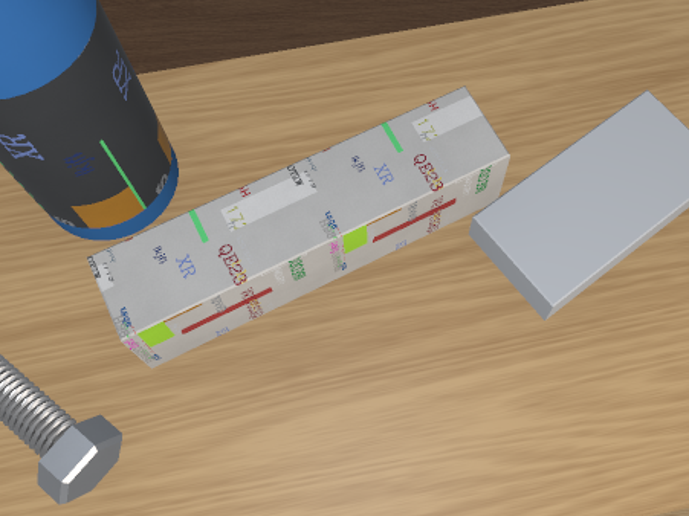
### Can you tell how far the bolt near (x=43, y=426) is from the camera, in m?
0.347

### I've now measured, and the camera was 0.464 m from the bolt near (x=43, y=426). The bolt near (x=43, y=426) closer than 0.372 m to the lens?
No

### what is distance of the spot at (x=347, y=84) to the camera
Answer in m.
0.57

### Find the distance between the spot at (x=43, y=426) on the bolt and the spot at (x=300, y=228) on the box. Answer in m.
0.177

